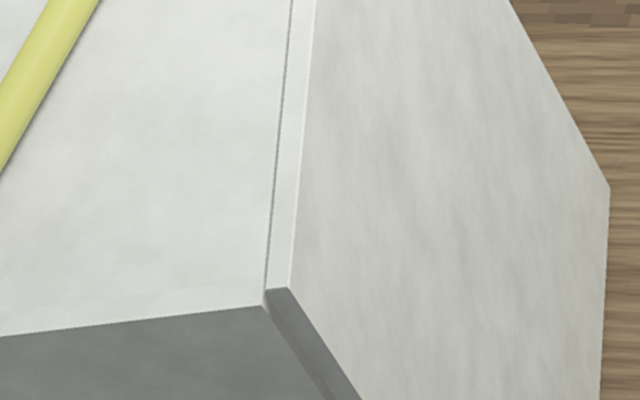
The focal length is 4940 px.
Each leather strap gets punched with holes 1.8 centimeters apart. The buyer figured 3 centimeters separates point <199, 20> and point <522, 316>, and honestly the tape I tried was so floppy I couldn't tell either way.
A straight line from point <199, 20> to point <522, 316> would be 38 centimeters long.
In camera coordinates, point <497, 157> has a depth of 300 centimeters.
